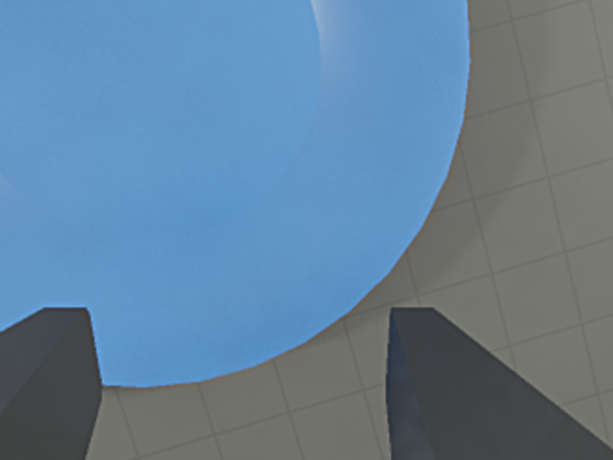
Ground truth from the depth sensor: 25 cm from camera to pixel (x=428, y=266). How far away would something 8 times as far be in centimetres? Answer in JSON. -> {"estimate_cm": 200}
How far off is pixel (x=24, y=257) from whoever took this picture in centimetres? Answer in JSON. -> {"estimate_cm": 22.7}
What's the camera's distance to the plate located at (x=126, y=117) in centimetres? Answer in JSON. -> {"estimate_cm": 23.1}
